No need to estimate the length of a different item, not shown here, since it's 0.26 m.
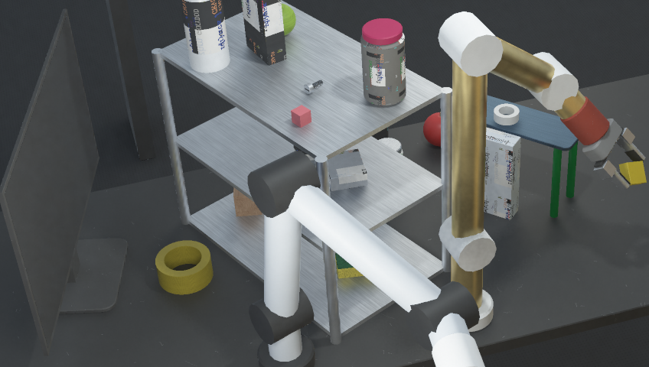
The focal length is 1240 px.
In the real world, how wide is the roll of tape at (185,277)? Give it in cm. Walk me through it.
Depth ≈ 245.8 cm
Opposite edges: (156, 272), (211, 263)
Apparent span = sqrt((211 - 156)^2 + (272 - 263)^2) = 56 px
Real span = depth * apparent span / focal length = 245.8 * 56 / 1240 = 11.1 cm
